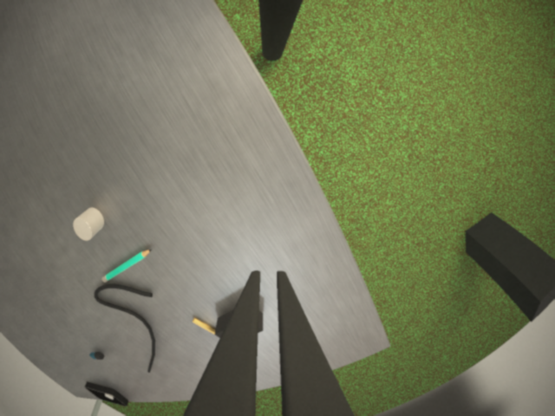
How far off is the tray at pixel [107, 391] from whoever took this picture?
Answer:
about 0.41 m
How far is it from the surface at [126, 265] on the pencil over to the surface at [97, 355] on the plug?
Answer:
about 0.296 m
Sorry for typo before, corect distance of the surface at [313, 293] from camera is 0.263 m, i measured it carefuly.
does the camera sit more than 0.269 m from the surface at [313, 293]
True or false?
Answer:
false
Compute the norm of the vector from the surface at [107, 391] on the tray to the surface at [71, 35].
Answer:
about 0.717 m
